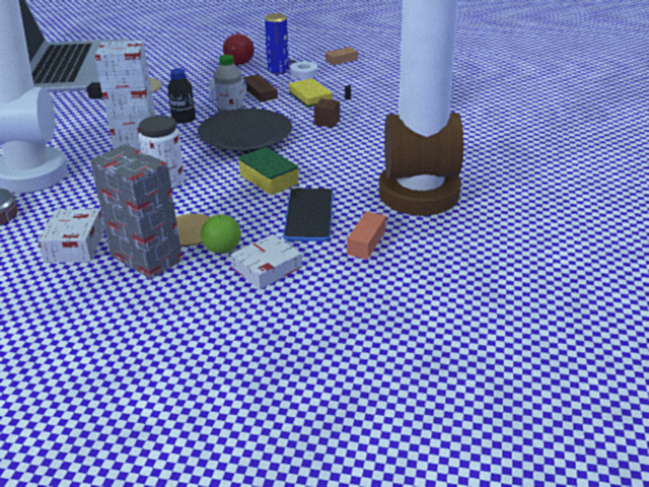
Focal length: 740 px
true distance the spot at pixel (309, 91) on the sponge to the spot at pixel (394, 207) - 48.8cm
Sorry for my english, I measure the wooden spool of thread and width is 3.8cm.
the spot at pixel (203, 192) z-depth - 133.9cm
